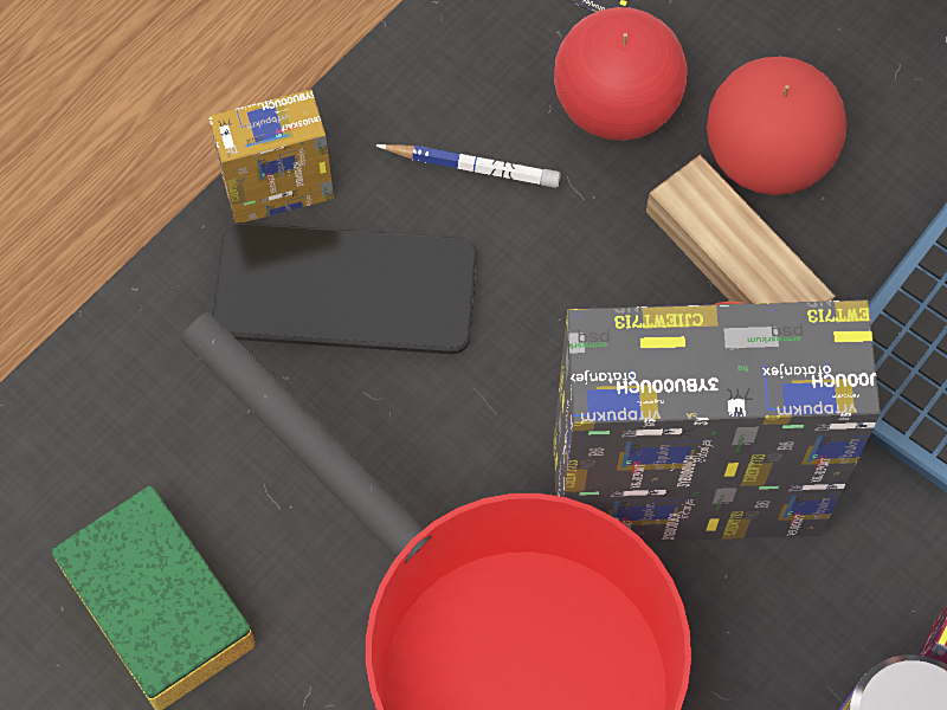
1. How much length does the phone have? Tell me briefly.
close to 0.15 m
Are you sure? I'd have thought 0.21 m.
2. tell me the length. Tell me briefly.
around 0.15 m
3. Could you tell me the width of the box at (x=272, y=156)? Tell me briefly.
Around 0.06 m across.
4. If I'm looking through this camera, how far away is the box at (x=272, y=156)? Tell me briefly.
Around 1.29 m.
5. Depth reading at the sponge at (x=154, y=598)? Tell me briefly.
Around 1.23 m.
